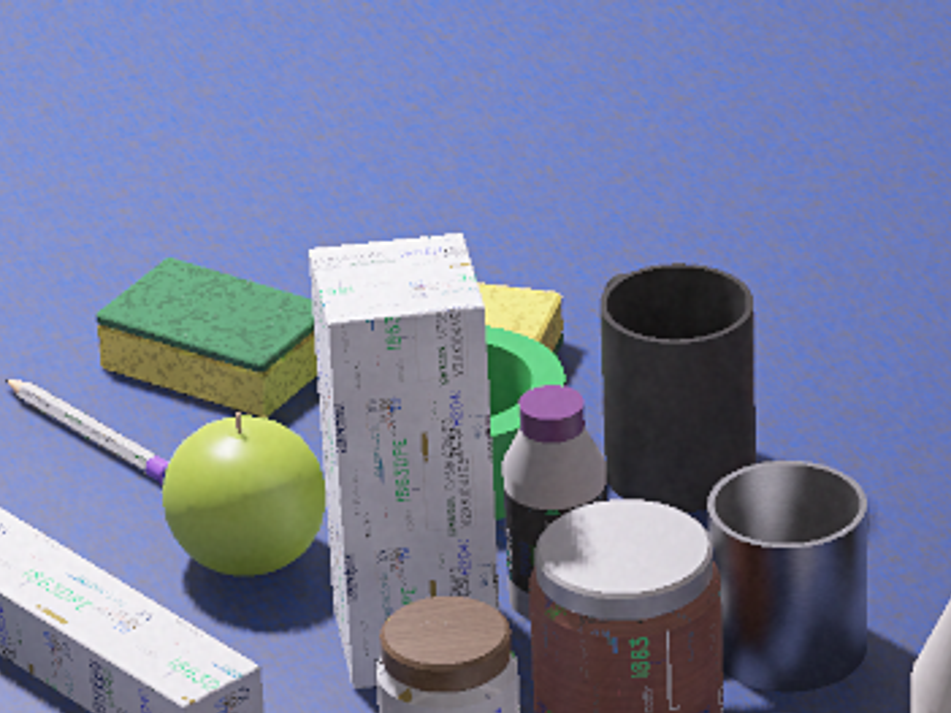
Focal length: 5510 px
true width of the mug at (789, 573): 7cm.
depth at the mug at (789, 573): 251cm.
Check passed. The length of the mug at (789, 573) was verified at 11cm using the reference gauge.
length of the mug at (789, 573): 11cm.
